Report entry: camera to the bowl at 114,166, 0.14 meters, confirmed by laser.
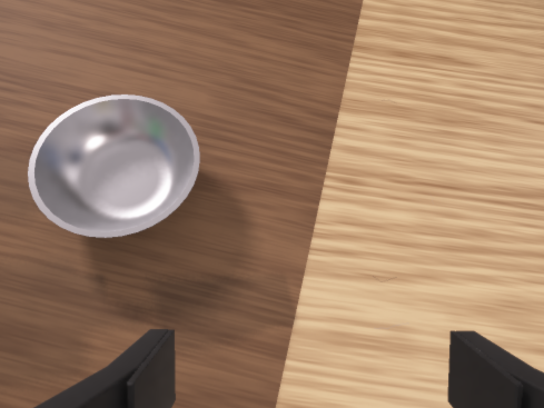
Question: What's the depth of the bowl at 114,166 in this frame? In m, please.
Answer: 0.14 meters

